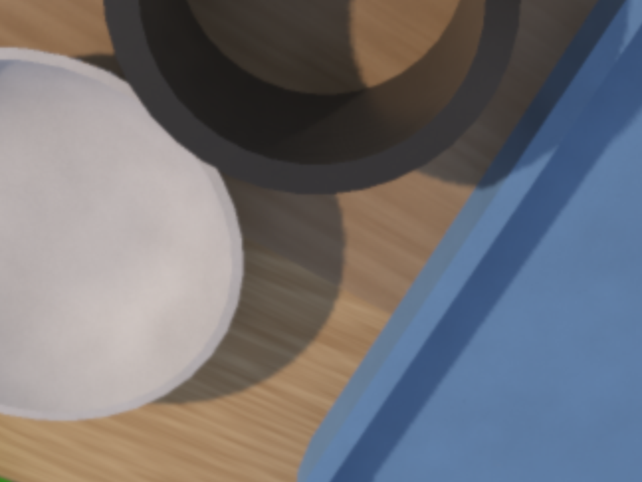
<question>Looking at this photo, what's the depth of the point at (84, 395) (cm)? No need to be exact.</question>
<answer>32 cm</answer>
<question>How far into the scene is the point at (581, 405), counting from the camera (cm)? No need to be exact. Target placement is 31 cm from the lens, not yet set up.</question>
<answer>34 cm</answer>
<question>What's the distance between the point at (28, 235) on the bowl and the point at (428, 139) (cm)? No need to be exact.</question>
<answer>13 cm</answer>
